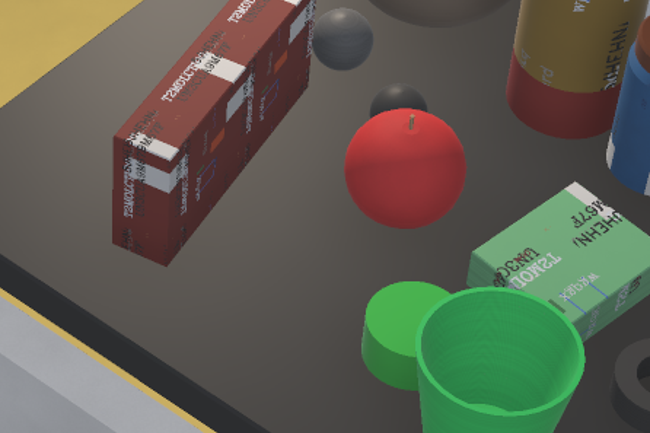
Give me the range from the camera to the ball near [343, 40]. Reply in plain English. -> The depth is 1.49 meters.
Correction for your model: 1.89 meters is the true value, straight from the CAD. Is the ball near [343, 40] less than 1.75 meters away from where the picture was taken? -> no
